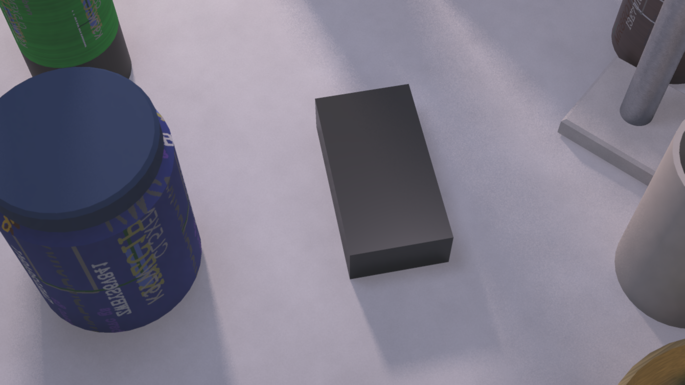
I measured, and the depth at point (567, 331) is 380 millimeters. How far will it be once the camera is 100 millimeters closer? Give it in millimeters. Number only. 280
